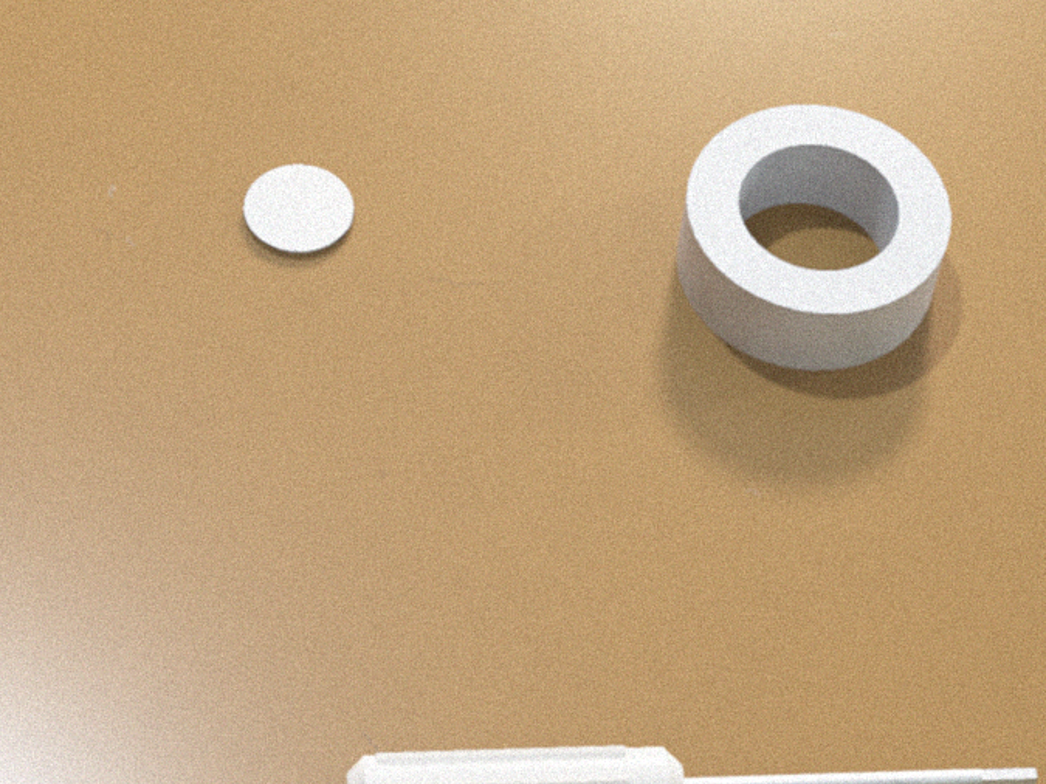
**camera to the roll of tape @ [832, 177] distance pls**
63.1 cm.

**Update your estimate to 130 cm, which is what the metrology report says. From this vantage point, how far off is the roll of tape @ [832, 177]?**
130 cm.

